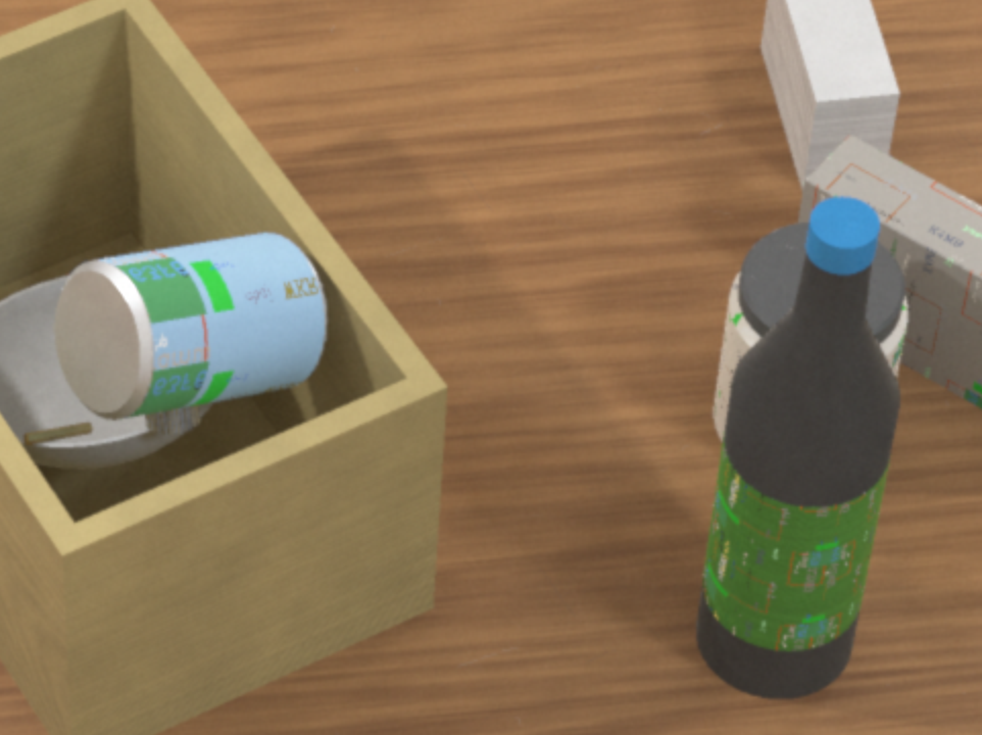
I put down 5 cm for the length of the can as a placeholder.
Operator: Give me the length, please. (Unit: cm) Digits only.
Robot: 13
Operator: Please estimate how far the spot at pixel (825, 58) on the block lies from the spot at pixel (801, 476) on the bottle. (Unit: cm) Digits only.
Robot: 38
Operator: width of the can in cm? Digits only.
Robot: 7
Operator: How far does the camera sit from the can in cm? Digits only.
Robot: 193
